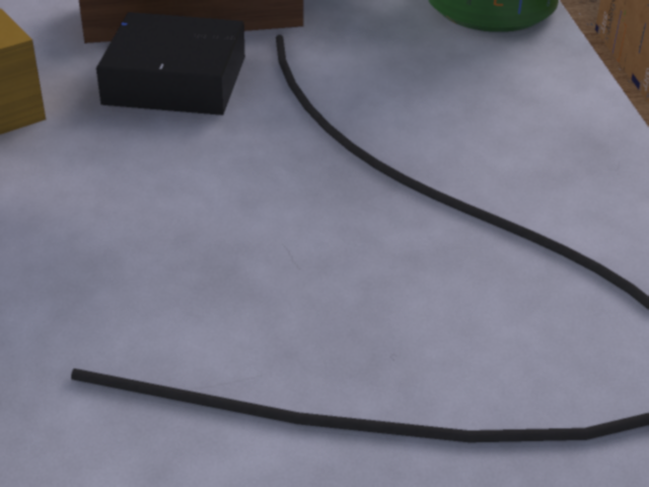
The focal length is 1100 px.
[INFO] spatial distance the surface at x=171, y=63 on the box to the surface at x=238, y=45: 4.2 cm
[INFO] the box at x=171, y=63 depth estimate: 52.1 cm
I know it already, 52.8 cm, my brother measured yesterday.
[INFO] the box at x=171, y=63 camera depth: 52.8 cm
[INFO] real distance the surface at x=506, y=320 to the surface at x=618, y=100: 17.8 cm
